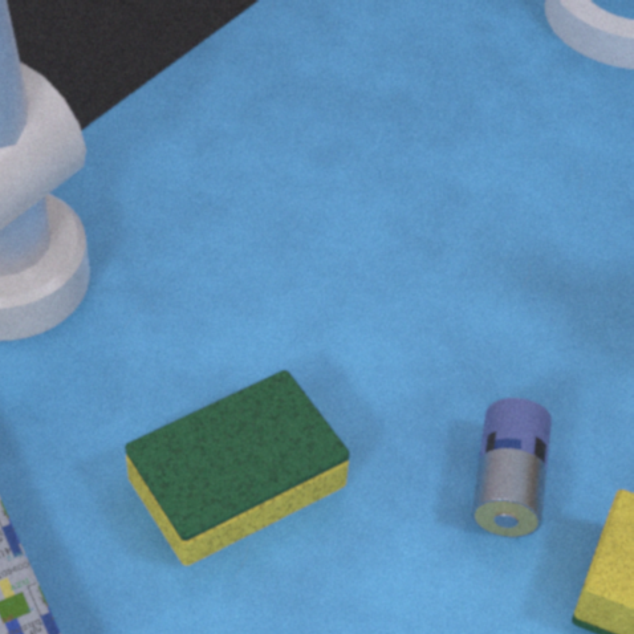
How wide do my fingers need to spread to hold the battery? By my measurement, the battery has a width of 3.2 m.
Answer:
That 3.2 m doesn't fit this picture. I'd estimate 3.2 cm.
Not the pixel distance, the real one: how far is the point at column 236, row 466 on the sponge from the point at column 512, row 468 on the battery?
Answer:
13.2 cm
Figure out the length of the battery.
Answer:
6.9 cm
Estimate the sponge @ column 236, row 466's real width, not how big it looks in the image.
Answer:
6.6 cm
